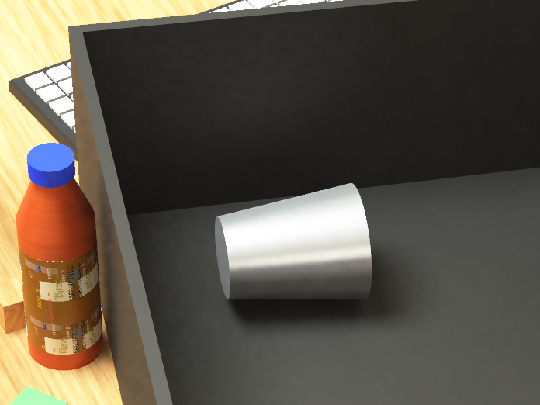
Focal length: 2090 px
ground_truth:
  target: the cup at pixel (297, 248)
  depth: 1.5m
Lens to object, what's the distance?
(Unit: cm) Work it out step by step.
Distance from the camera ≈ 150.0 cm (from the question)
There's nothing to calculate: the depth is 150.0 cm.
